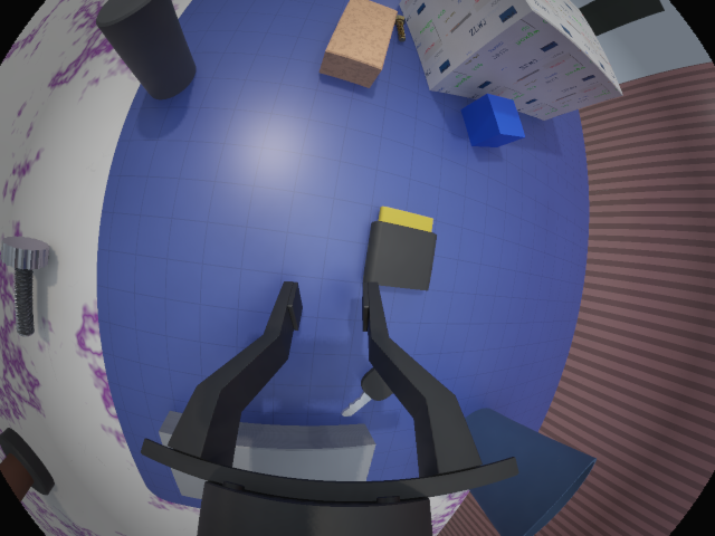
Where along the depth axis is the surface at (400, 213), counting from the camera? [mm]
About 129mm.

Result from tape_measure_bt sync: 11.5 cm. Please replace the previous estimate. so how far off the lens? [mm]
115mm.

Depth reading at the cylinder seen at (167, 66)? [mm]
About 61mm.

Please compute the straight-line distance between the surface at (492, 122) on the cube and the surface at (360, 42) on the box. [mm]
About 80mm.

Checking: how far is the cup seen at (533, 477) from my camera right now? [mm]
About 79mm.

